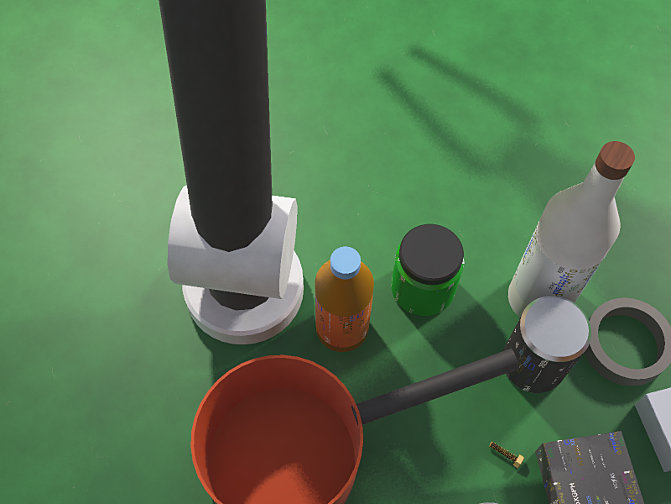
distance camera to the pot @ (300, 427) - 0.922 m
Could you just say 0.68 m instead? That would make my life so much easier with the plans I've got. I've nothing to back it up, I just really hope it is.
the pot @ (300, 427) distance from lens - 0.922 m
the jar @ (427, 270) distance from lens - 0.91 m
